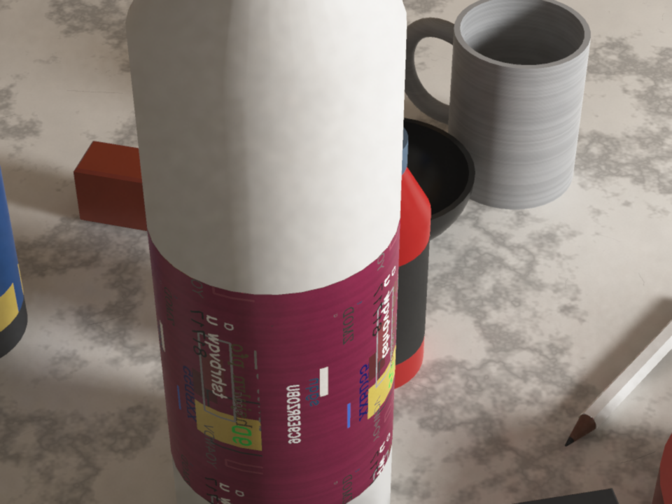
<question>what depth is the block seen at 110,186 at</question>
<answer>Approx. 74.4 cm.</answer>
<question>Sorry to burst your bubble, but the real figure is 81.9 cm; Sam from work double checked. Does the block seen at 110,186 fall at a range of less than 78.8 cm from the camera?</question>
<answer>No.</answer>
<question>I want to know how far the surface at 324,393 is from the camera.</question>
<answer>Approx. 58.5 cm.</answer>
